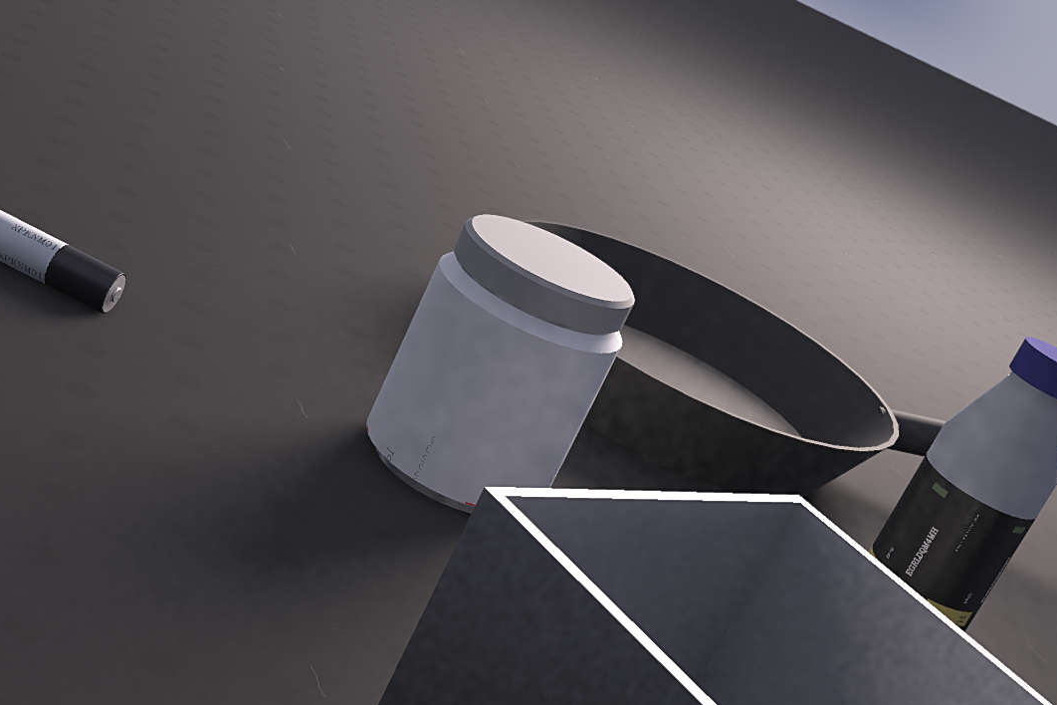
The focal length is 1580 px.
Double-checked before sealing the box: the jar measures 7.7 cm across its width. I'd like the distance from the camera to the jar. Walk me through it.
Actual span ~ 7.7 cm (as stated)
Endpoints: (410, 324), (586, 413)
Span in the image = sqrt((586 - 410)**2 + (413 - 324)**2) = 197 px
Depth = focal length * actual span / span in the image = 1580 * 7.7 / 197 = 61.8 cm
